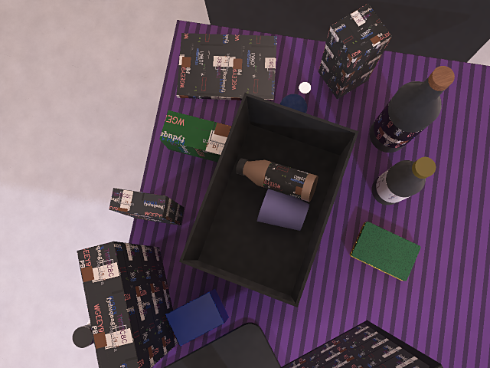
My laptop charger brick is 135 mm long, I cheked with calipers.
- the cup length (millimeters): 81
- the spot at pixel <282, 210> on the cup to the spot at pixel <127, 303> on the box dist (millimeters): 334
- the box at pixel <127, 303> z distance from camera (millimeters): 648
